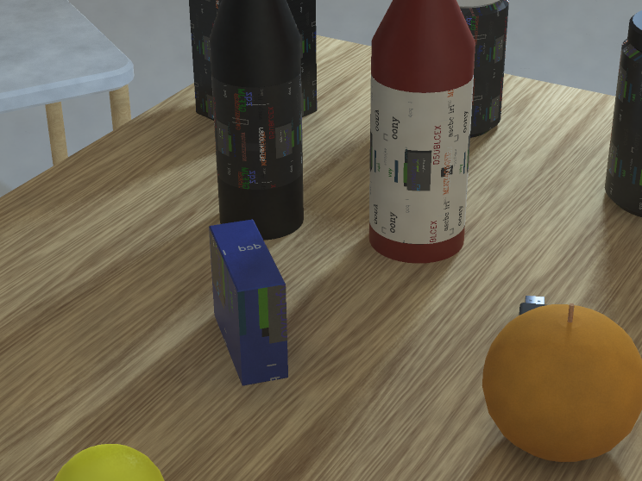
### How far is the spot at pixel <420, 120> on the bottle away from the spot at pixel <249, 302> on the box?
approx. 0.175 m

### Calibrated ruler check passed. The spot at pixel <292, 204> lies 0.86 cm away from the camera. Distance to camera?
Roughly 0.857 m. The 0.86 cm figure must have the wrong number or unit.

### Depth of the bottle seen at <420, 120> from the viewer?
approx. 0.778 m

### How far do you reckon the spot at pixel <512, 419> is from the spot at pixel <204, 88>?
approx. 0.489 m

